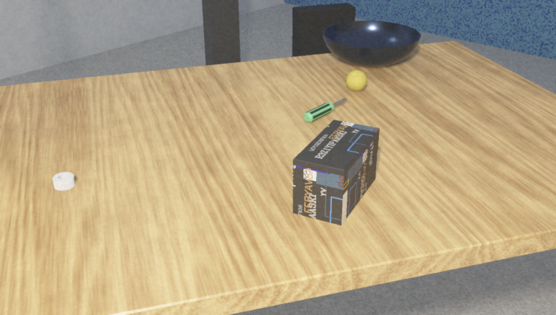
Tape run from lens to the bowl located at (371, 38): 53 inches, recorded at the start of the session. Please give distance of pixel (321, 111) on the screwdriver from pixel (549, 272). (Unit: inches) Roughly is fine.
56

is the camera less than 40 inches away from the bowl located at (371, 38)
No.

